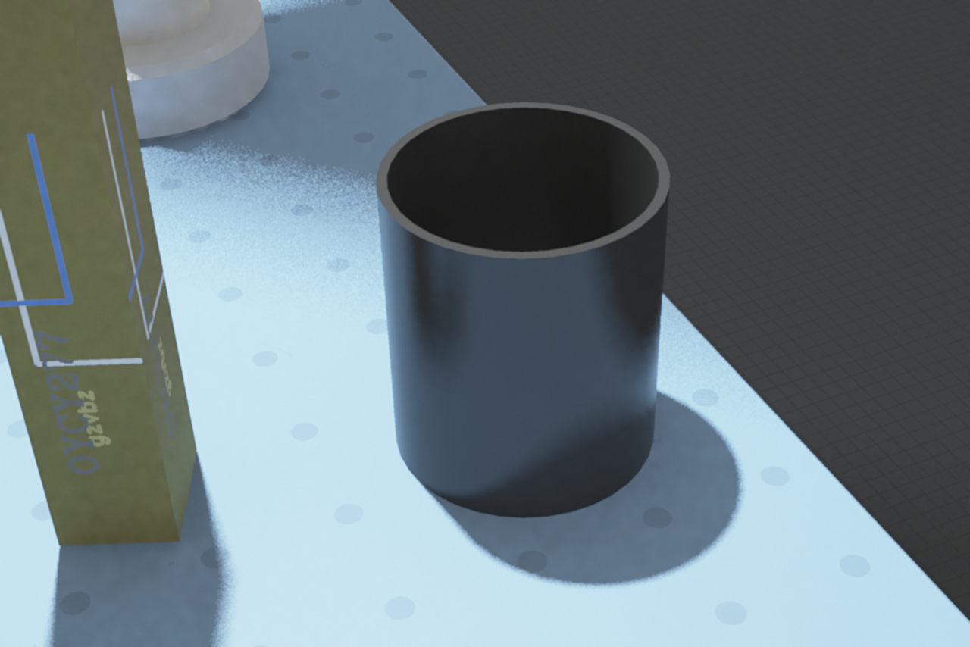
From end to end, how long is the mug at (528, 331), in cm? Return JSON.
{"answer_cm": 12.5}

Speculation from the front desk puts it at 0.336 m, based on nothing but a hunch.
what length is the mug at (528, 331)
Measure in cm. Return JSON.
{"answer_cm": 12.5}

